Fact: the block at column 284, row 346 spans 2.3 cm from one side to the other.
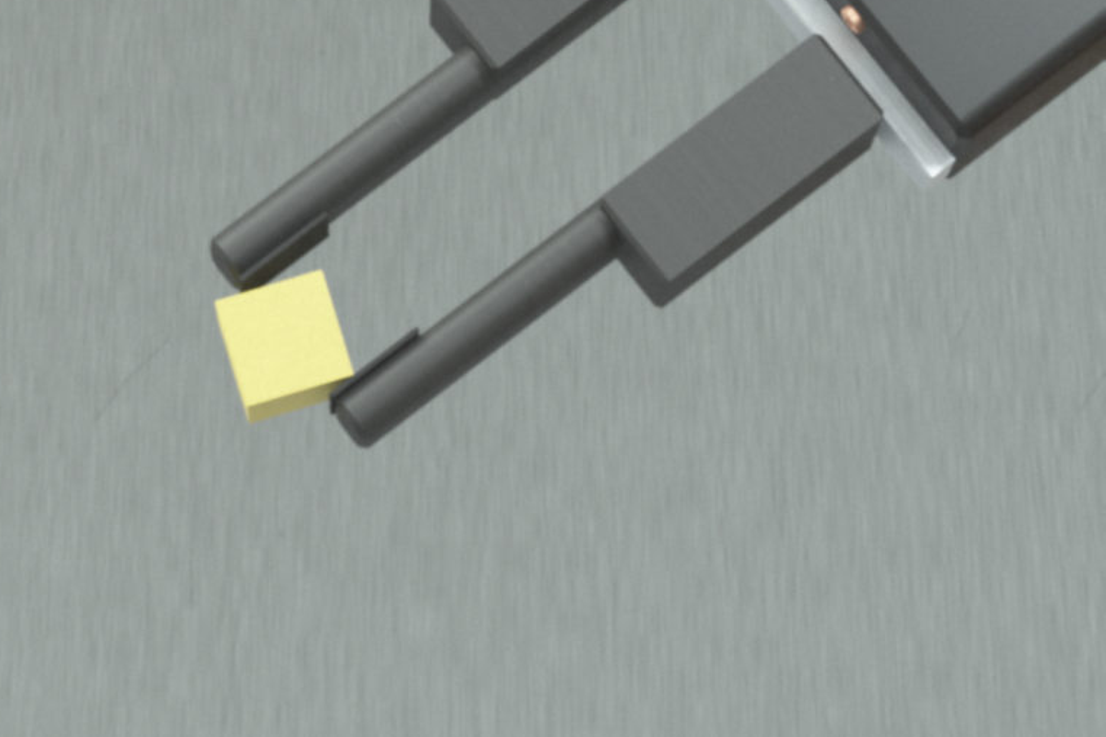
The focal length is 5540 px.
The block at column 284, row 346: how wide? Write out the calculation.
True size = 2.3 cm (from the question)
There's nothing to calculate: the width is 2.3 cm.
